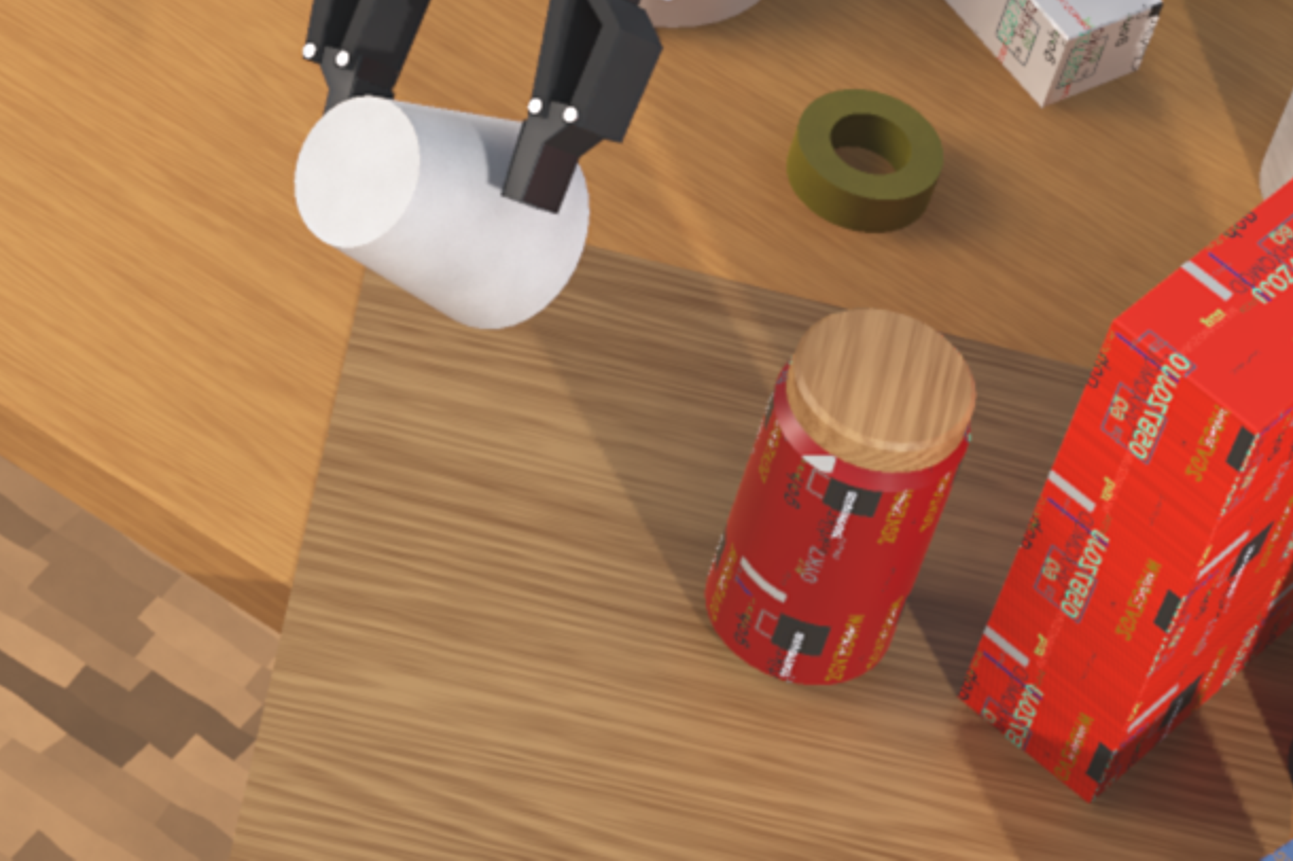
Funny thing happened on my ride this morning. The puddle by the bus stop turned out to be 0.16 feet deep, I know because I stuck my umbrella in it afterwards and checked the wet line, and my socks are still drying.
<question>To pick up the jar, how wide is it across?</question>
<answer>0.2 feet</answer>
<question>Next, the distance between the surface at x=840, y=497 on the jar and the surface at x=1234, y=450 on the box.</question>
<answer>0.5 feet</answer>
